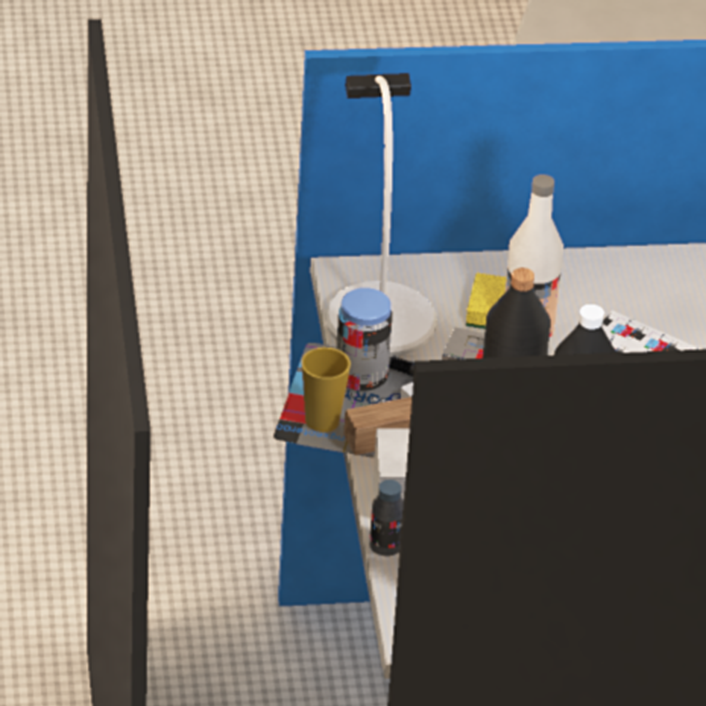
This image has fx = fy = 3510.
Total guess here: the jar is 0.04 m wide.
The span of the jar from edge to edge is 0.07 m.
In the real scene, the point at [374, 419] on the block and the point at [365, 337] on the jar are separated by 0.12 m, point to point.
